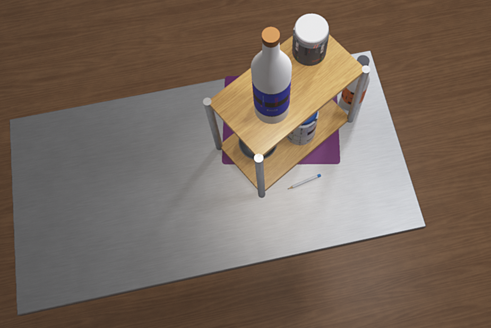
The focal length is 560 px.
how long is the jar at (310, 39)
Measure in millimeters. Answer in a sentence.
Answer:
The longest visible dimension of the jar at (310, 39) is 115 mm.
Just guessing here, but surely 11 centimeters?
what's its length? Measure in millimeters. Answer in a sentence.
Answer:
The true length of the jar at (310, 39), not its pixel size, is 115 mm.
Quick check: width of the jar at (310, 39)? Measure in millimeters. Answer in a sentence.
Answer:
The jar at (310, 39) has a width of 73 mm.
